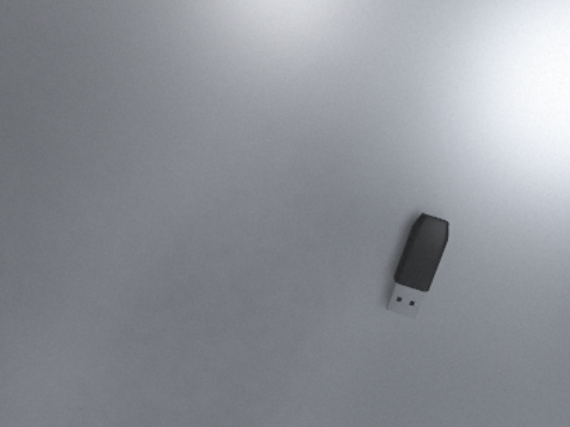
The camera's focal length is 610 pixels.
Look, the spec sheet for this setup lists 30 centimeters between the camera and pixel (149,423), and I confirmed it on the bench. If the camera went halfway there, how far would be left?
15 centimeters
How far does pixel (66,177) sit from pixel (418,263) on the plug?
approximately 16 centimeters
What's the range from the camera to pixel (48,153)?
approximately 27.7 centimeters
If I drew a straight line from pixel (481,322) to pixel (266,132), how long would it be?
approximately 13.2 centimeters
